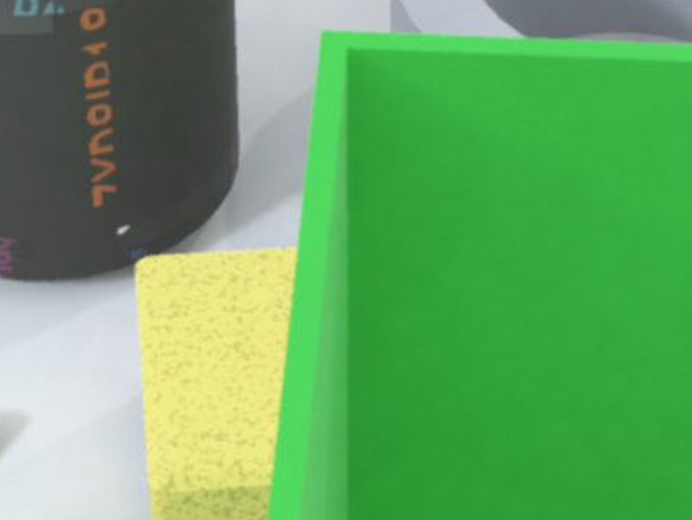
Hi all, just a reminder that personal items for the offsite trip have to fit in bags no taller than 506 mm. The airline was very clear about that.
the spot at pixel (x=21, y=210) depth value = 658 mm
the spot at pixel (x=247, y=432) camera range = 590 mm
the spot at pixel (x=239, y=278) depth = 623 mm
